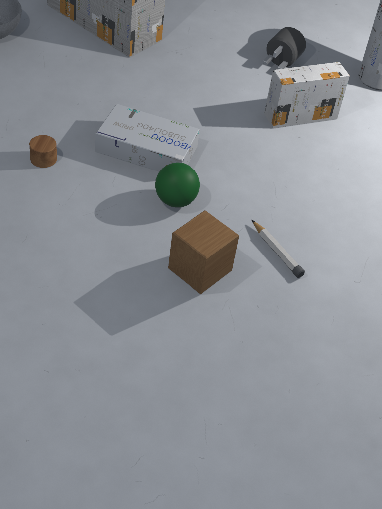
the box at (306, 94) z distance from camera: 38.9 inches
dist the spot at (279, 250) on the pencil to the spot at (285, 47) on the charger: 13.4 inches
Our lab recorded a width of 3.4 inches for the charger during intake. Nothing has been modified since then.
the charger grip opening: 3.4 inches
